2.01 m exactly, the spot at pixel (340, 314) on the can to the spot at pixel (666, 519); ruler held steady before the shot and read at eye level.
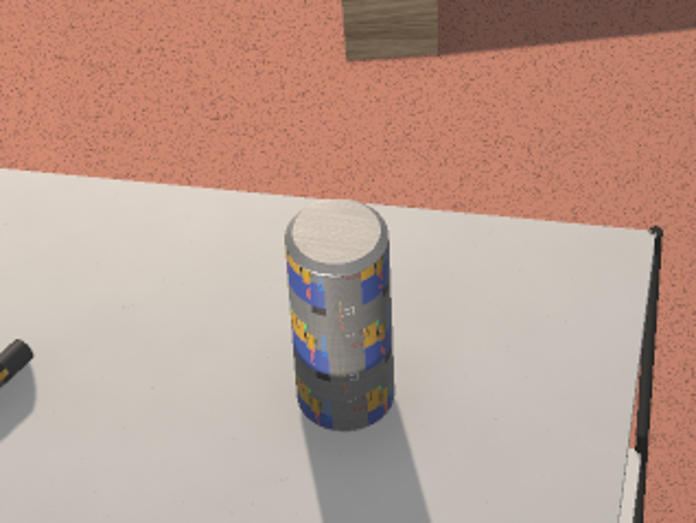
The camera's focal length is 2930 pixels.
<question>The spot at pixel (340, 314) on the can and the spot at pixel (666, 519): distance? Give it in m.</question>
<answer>2.01 m</answer>
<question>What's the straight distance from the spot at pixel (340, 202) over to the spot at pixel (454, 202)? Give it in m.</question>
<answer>I get 2.32 m.</answer>
